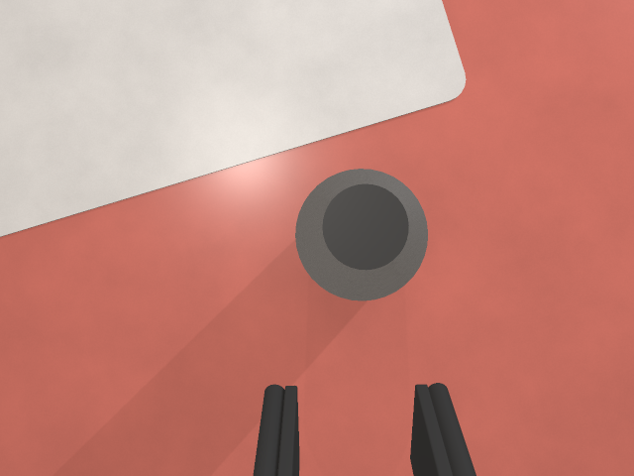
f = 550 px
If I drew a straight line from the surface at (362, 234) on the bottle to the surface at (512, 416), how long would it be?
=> About 8 inches
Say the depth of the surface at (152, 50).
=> About 13.8 inches
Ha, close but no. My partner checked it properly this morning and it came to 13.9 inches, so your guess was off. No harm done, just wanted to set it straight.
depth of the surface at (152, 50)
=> 13.9 inches
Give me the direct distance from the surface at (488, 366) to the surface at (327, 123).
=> About 7 inches
